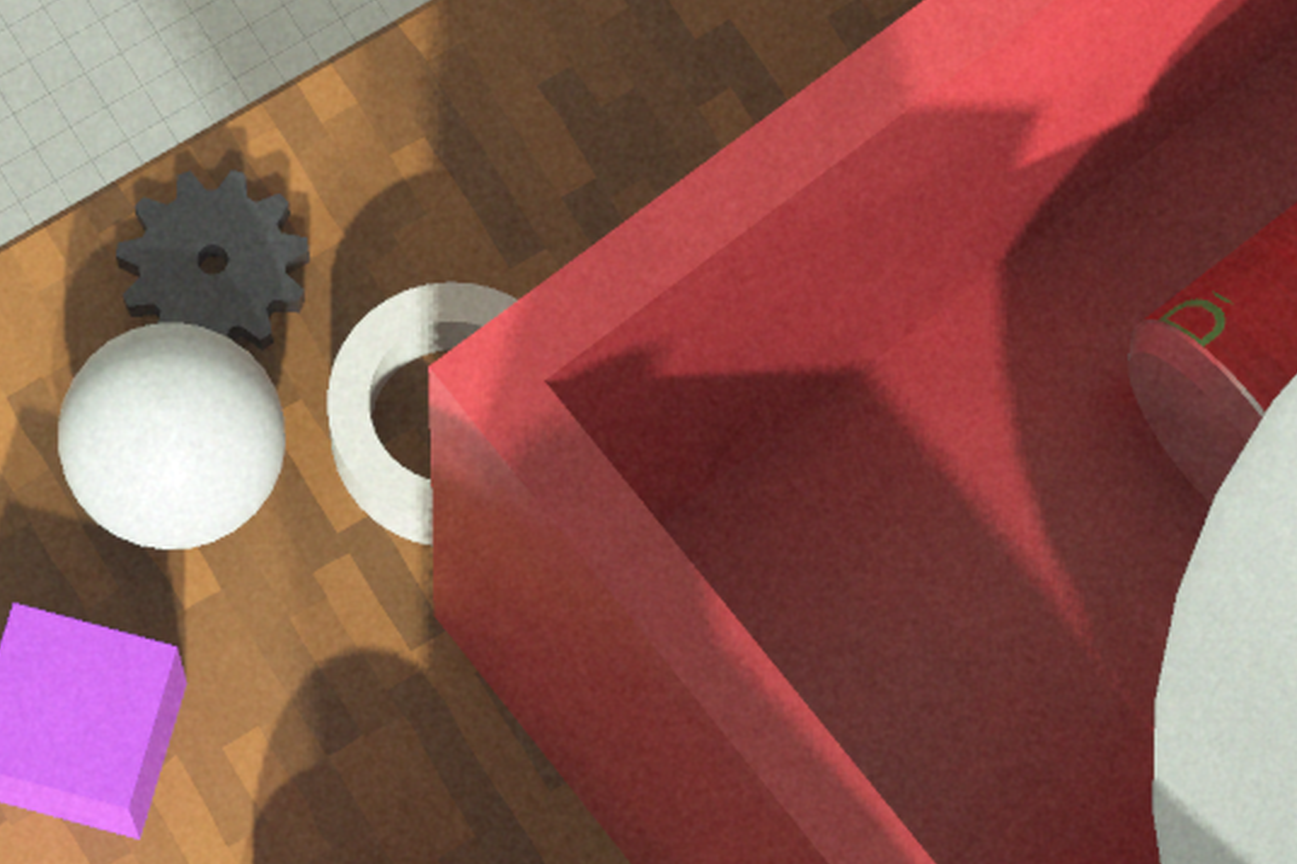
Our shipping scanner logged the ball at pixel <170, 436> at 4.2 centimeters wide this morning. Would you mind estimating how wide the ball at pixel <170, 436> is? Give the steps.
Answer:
Actual size: about 4.2 cm (given)
No estimate is needed, so the answer is 4.2 cm.
